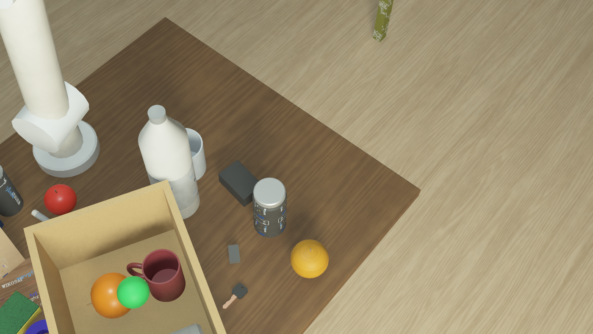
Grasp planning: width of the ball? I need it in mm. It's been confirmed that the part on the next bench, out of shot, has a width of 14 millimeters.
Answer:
Close to 55 millimeters.
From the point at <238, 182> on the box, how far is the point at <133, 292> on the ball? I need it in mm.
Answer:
Roughly 332 millimeters.
